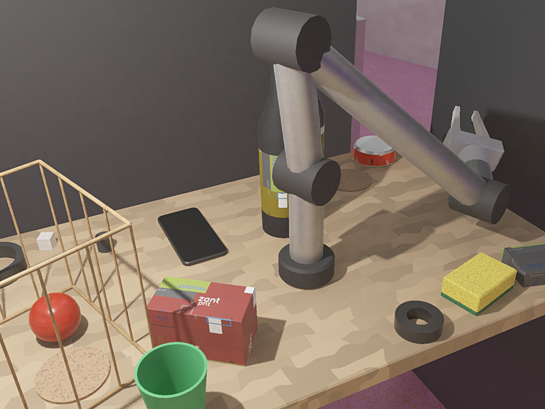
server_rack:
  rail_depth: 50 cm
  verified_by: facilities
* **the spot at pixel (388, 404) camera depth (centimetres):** 153
